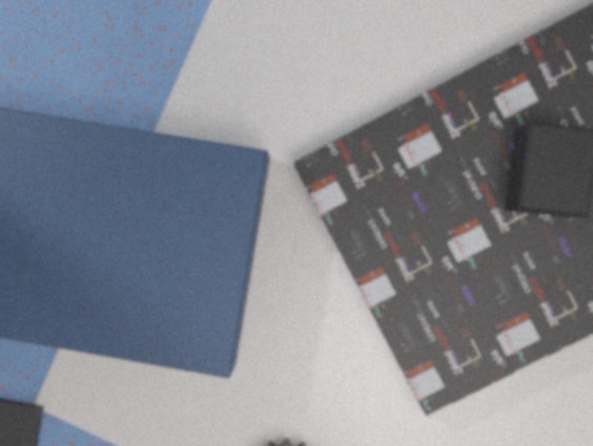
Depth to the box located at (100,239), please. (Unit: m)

0.327 m.

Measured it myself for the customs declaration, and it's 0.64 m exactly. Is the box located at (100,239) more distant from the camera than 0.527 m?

Yes.

